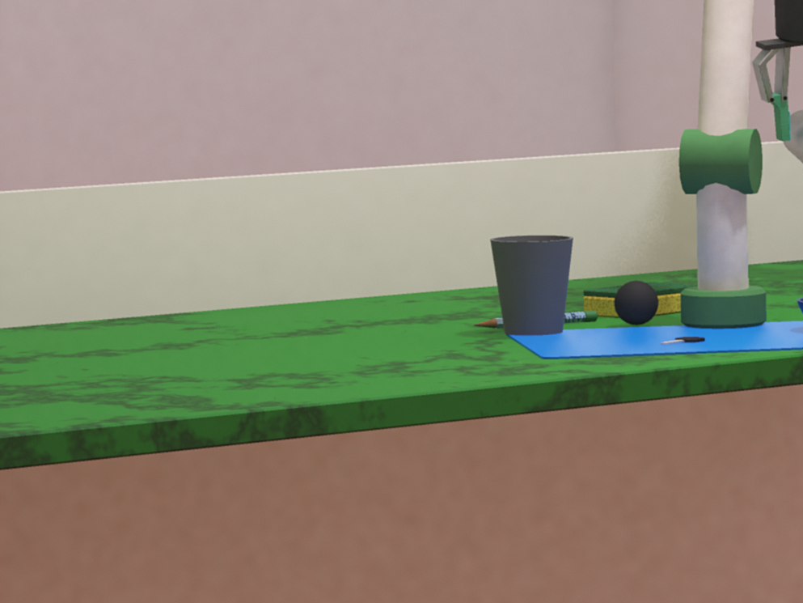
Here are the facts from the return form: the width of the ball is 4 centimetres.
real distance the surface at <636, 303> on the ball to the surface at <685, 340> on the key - 15 centimetres
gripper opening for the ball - 4 centimetres
